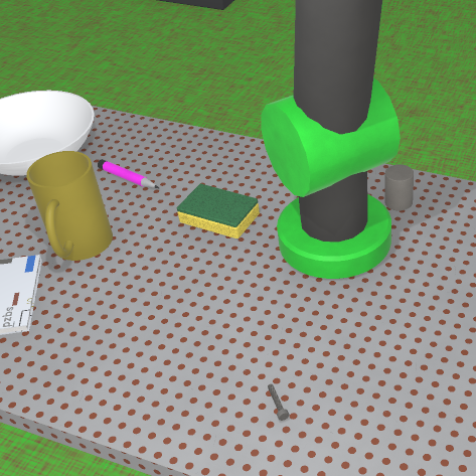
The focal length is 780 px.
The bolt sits 0.76 m from the camera.
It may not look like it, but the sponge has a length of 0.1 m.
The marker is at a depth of 1.13 m.
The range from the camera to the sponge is 1.04 m.
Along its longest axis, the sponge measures 0.1 m.
